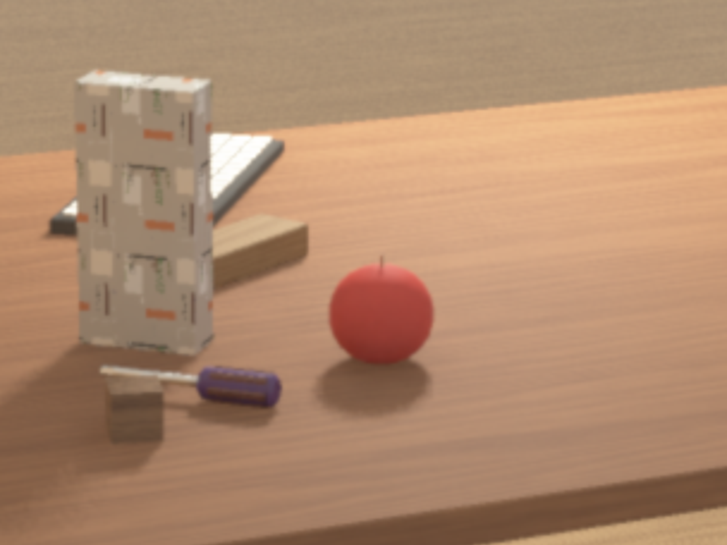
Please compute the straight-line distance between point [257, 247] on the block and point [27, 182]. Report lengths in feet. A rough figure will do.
1 ft
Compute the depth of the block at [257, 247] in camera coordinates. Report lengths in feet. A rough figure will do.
9 ft
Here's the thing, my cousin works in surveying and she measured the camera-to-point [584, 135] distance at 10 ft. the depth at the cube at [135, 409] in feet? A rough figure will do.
7 ft
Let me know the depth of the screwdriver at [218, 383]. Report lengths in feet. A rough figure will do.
8 ft
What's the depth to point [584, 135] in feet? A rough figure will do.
10 ft
